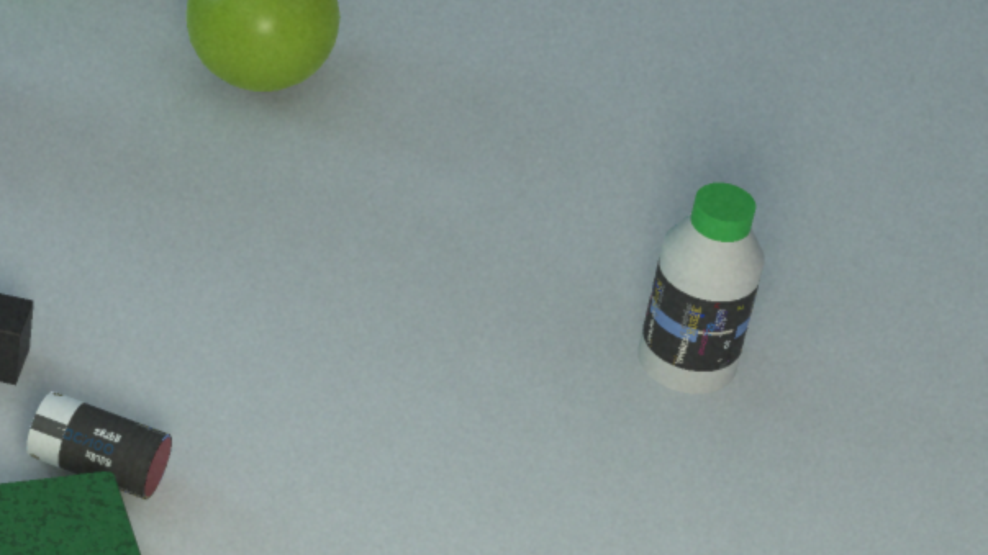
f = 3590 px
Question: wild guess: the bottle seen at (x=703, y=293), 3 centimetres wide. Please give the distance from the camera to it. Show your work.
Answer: Real size ≈ 5.0 cm
Edges: (656, 275), (754, 300)
Size in pixels = √((754 − 656)² + (300 − 275)²) = 101 px
Depth = focal length × real size ÷ size in pixels = 3590 × 5.0 ÷ 101 = 177.7 cm
